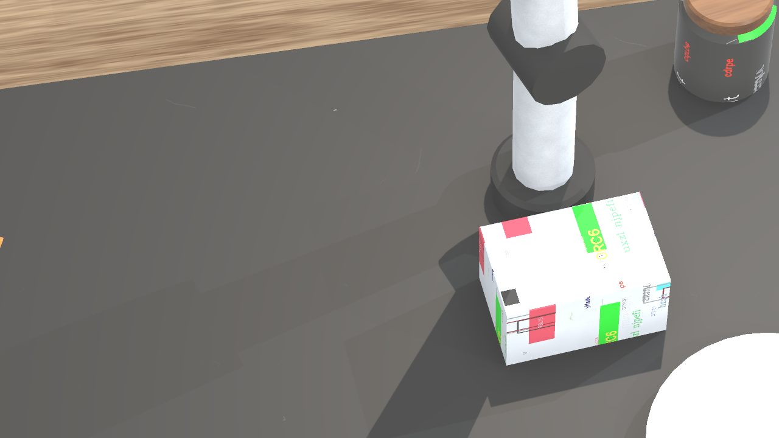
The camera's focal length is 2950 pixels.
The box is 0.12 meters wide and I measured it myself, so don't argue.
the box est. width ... 0.12 meters
